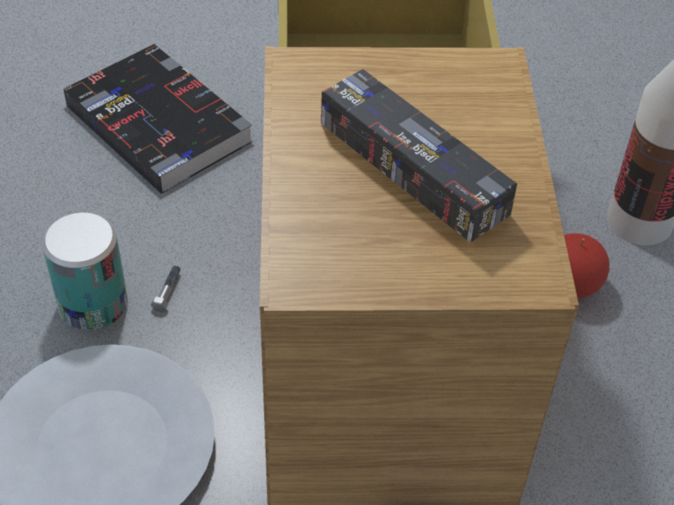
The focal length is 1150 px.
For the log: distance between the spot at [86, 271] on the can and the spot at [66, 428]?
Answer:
6.1 in
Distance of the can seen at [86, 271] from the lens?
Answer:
44.7 in
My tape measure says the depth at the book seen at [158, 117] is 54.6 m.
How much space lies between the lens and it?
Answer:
That 54.6 m doesn't fit this picture. I'd estimate 54.6 in.
